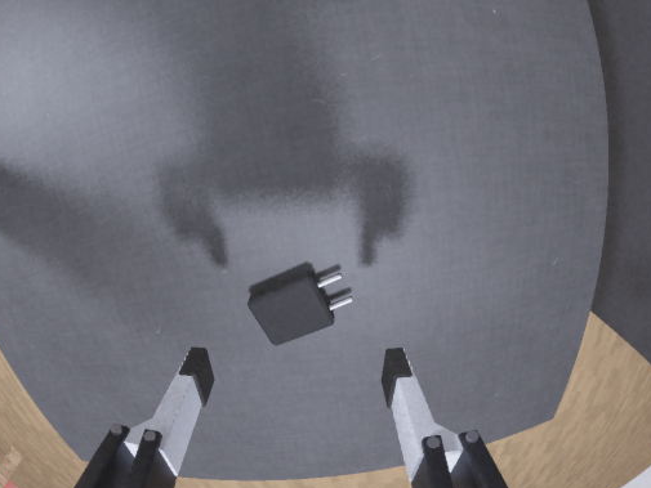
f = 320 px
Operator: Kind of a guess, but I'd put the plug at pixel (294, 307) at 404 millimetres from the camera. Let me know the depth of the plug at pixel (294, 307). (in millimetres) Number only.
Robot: 205
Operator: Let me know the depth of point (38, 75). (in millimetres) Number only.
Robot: 154
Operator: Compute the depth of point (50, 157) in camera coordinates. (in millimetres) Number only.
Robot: 178
